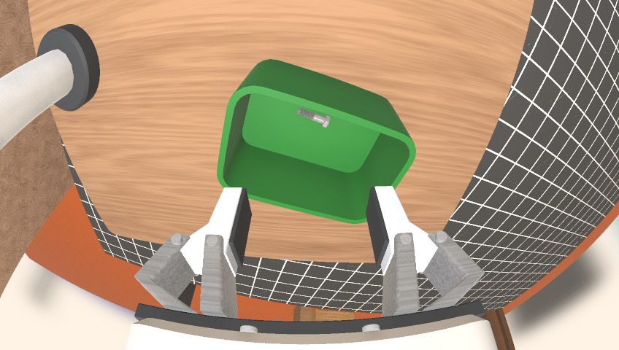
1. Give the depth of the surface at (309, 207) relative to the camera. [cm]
That's 19.8 cm.
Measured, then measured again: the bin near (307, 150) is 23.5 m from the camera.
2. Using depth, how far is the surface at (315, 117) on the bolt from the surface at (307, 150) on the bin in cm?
Close to 3.8 cm.
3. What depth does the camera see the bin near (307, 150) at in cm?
I think there's been a mix-up: it looks like 23.5 cm, not 23.5 m.
